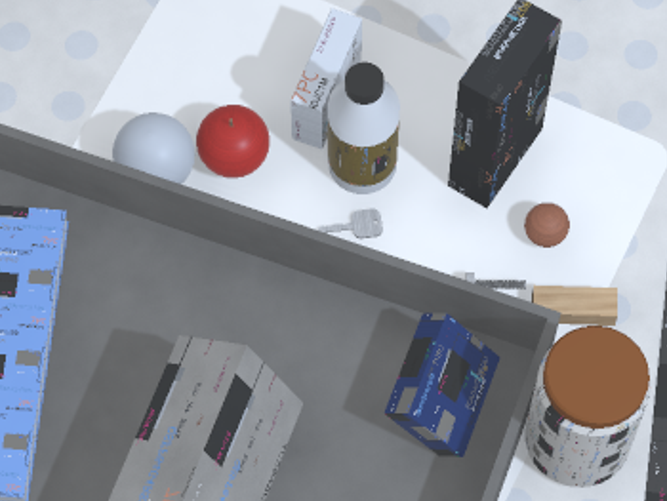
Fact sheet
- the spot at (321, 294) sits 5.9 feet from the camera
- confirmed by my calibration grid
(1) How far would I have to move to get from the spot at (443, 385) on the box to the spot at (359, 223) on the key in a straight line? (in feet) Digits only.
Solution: 0.6
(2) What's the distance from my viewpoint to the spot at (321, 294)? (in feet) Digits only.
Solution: 5.9
